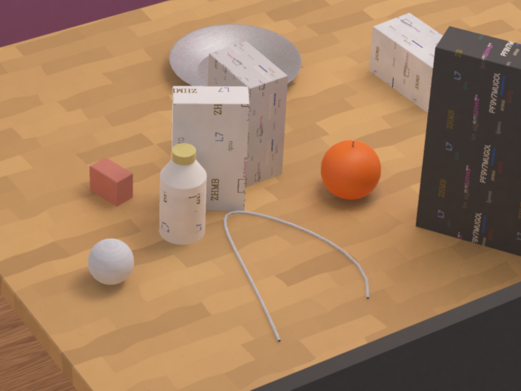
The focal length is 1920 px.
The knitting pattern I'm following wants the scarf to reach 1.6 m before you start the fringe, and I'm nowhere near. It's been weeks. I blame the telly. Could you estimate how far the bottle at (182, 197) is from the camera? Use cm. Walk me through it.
Real size: about 5.8 cm
Edges: (159, 193), (206, 194)
Apparent size = sqrt((206 - 159)^2 + (194 - 193)^2) = 47 px
Depth = focal length * real size / apparent size = 1920 * 5.8 / 47 = 236.9 cm
